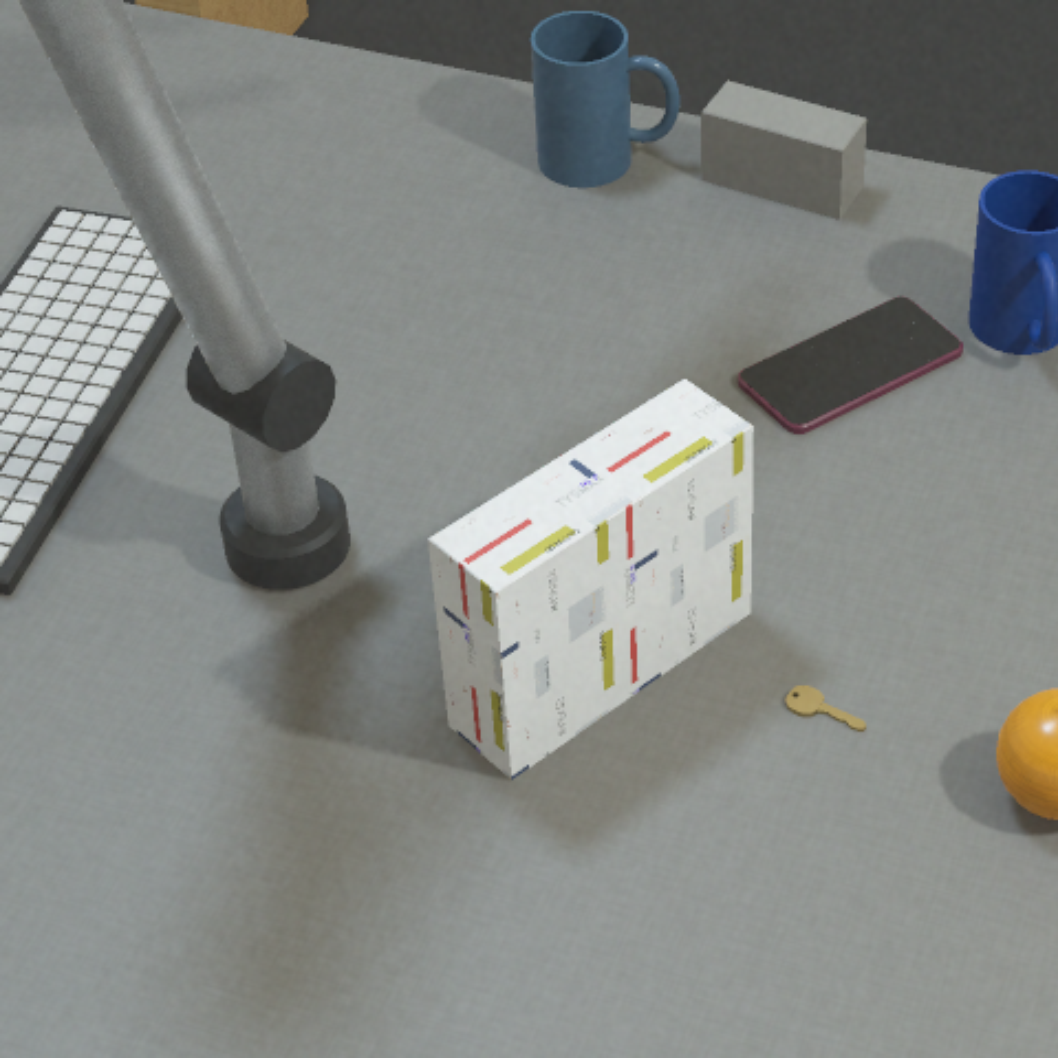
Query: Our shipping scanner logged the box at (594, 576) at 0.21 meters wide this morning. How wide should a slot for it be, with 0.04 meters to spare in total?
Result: 0.25 meters
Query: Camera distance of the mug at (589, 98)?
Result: 1.76 meters
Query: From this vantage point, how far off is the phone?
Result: 1.66 meters
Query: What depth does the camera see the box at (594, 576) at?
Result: 1.37 meters
